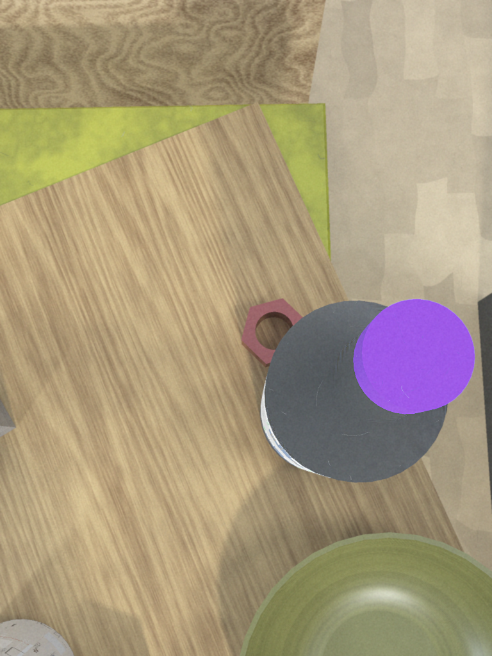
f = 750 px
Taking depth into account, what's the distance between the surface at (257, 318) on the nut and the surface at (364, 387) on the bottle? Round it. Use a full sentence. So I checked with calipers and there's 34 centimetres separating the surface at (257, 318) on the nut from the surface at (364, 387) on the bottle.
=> The surface at (257, 318) on the nut and the surface at (364, 387) on the bottle are 34 centimetres apart.
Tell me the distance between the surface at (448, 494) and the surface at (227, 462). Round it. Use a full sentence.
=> The direct distance between the surface at (448, 494) and the surface at (227, 462) works out to 107 centimetres.
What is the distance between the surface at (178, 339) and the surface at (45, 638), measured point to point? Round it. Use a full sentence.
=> Measured in 3D, the distance from the surface at (178, 339) to the surface at (45, 638) is 24 centimetres.
